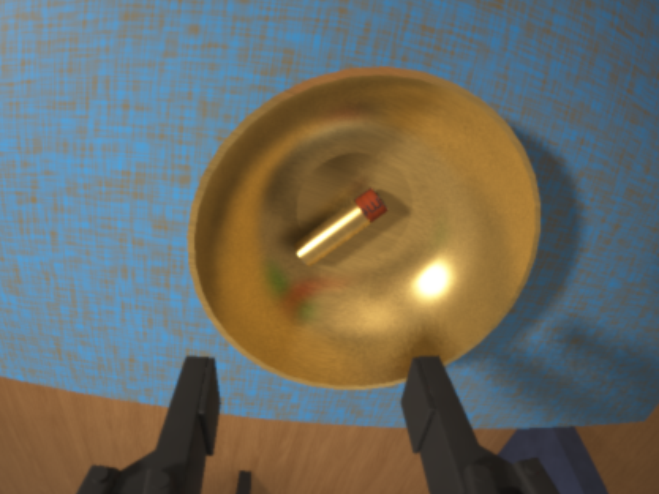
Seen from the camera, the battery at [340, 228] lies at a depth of 21 cm.
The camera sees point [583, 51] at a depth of 20 cm.
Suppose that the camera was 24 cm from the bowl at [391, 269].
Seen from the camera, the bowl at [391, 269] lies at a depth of 24 cm.
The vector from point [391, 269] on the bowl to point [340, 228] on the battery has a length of 5 cm.
